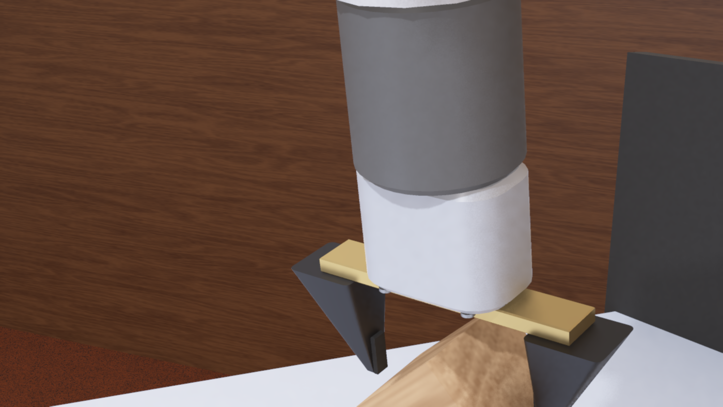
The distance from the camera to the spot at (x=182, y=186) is 3.313 metres.
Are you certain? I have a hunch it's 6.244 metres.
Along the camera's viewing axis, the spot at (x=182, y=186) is 3.313 metres out.
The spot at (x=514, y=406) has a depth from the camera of 0.414 metres.
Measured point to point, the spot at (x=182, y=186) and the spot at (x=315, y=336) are 0.559 metres apart.
